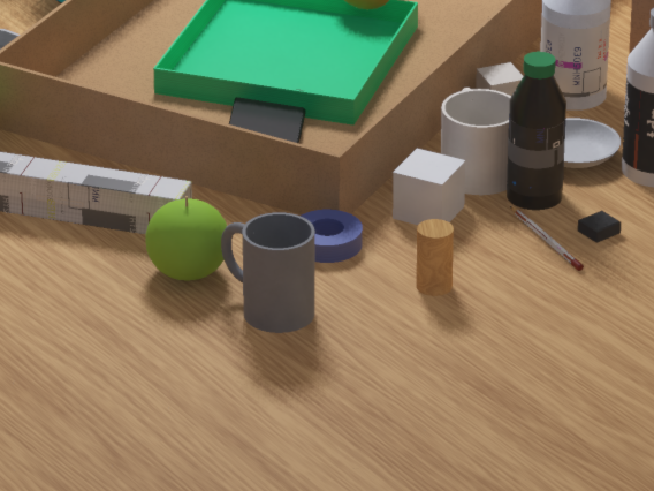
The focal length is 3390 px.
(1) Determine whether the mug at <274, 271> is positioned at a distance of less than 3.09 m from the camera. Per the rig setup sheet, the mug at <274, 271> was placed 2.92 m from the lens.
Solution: yes
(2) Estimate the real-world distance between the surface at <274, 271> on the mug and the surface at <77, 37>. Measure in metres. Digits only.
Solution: 0.54
